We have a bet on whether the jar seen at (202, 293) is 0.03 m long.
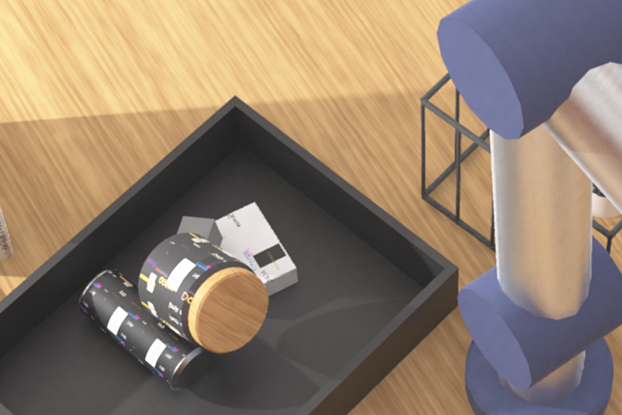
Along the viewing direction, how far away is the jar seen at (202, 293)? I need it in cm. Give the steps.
Real size ≈ 12.4 cm
Endpoints: (148, 257), (258, 330)
Size in pixels = √((258 - 148)² + (330 - 257)²) = 132 px
Focal length ≈ 2240 px
Distance = focal length × real size / size in pixels = 2240 × 12.4 / 132 = 210.4 cm
